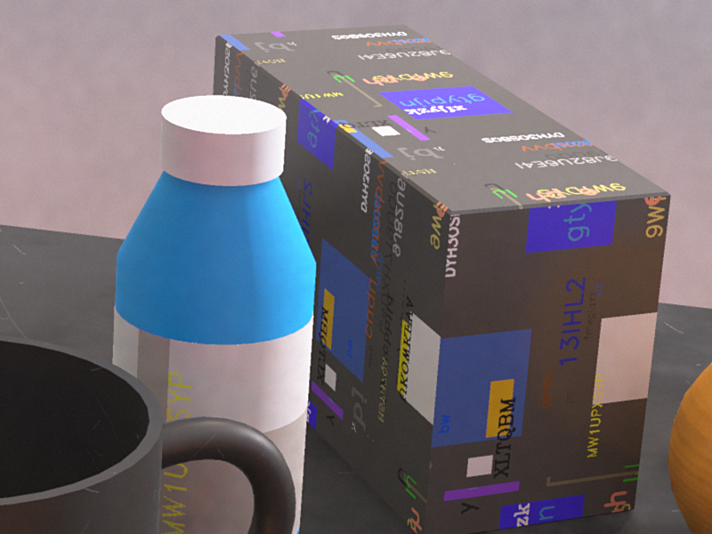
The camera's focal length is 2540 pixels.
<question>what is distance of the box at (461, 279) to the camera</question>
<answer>Looks like 655 millimeters.</answer>
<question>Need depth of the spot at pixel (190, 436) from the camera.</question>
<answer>578 millimeters or so.</answer>
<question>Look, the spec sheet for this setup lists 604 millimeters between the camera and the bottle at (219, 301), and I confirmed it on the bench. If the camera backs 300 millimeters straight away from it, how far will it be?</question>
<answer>Going by the figure you gave, it's 904 millimeters.</answer>
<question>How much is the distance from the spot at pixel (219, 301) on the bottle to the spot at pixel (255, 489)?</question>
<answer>Straight line: 46 millimeters.</answer>
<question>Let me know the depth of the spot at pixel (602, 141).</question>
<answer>It's 1010 millimeters away.</answer>
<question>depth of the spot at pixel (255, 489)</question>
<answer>That's 592 millimeters.</answer>
